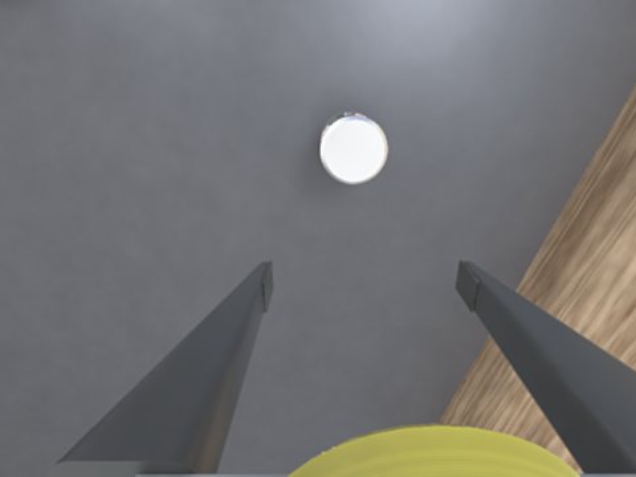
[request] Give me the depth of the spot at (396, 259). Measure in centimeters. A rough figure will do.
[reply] Depth: 56 centimeters.
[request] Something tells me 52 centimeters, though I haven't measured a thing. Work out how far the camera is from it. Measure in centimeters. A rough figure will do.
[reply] Somewhere near 56 centimeters.
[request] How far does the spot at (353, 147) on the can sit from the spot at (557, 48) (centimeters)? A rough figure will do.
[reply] Somewhere around 31 centimeters.
